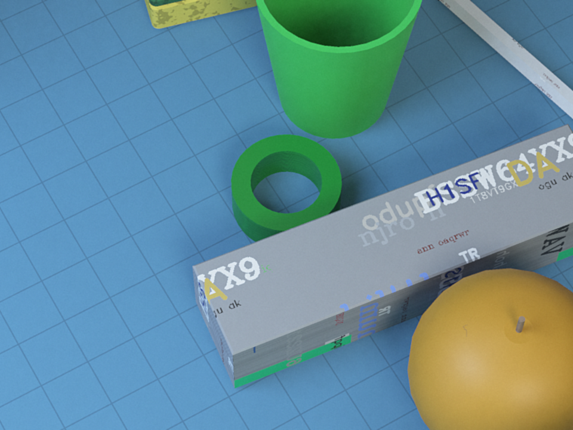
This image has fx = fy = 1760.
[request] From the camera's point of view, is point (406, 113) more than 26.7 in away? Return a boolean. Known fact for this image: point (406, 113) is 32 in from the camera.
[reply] True.
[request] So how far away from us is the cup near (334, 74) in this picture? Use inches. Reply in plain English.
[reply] 29.3 in.
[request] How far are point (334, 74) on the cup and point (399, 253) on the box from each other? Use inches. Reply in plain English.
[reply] I get 3.2 in.
